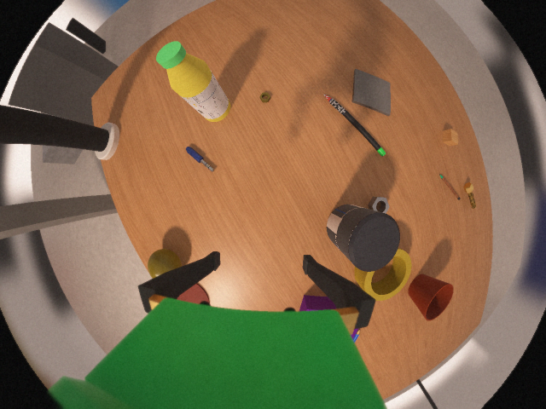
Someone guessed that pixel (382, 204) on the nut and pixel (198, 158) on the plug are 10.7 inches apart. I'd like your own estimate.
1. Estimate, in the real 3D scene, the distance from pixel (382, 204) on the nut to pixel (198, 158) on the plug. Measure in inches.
12.9
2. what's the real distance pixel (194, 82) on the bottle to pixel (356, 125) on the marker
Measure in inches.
10
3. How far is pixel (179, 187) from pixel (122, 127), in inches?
9.1
